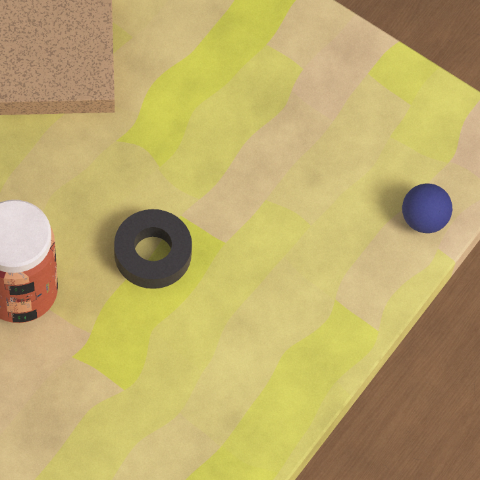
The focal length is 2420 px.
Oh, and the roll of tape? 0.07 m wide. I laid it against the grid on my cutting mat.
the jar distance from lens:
2.09 m
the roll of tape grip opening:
0.07 m
